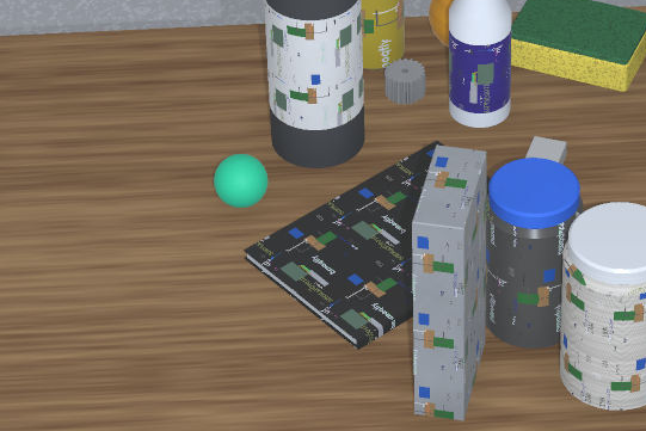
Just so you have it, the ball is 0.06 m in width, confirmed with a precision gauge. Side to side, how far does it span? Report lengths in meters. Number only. 0.06
